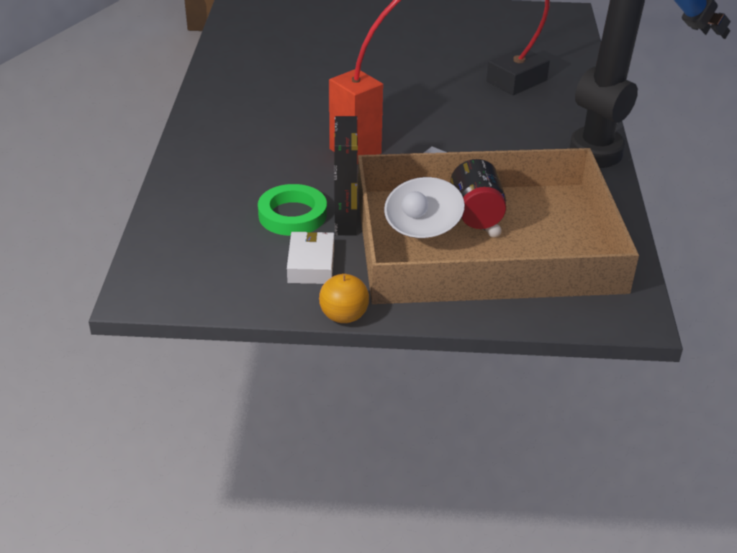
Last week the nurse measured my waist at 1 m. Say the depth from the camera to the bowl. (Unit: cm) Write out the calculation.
Physical span ≈ 12.6 cm
Opposite edges: (385, 208), (463, 208)
Span in pixels = 463 − 385 = 78 px
Focal length ≈ 1040 px
Distance = focal length × physical span / span in pixels = 1040 × 12.6 / 78 = 168.0 cm
